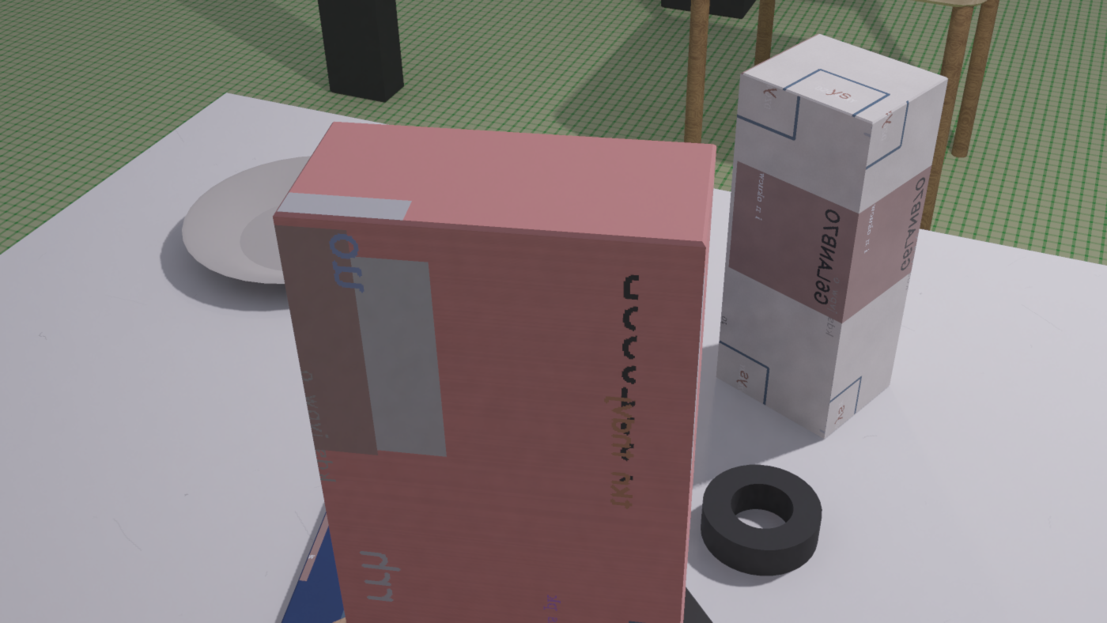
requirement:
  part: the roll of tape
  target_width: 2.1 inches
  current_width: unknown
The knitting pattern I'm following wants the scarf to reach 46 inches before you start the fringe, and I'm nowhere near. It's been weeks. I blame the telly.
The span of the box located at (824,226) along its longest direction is 8.4 inches.
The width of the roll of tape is 2.3 inches.
